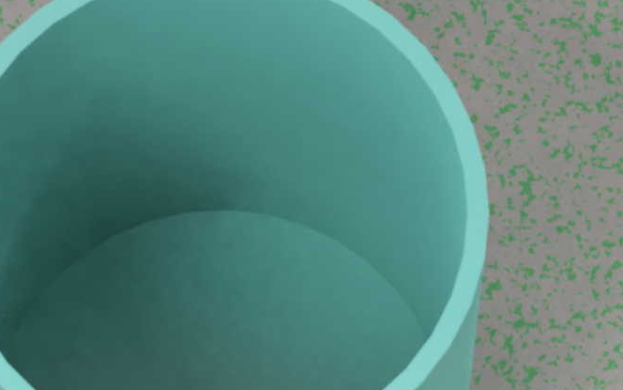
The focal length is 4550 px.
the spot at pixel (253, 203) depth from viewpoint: 743 millimeters
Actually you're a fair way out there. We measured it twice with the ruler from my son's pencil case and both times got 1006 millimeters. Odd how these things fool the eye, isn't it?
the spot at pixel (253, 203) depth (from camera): 1006 millimeters
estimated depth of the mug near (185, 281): 1006 millimeters
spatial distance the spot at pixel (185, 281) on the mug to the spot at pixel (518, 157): 81 millimeters
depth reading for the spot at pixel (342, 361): 999 millimeters
